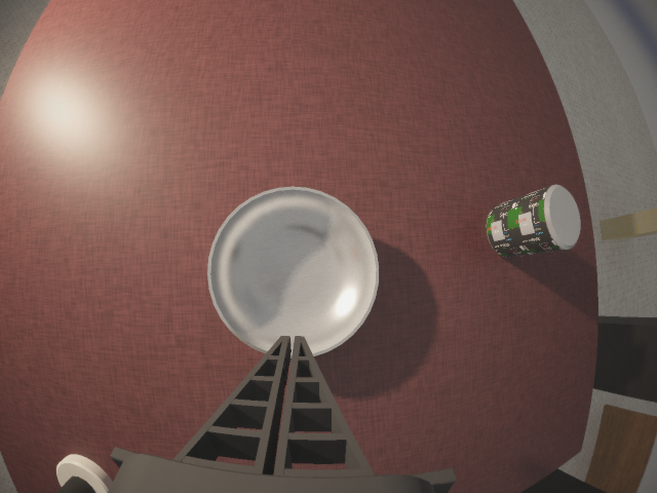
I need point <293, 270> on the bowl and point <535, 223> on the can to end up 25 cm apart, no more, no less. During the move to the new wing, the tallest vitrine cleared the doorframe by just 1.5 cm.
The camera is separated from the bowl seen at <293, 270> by 30 cm.
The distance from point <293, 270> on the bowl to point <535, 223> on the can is 27 cm.
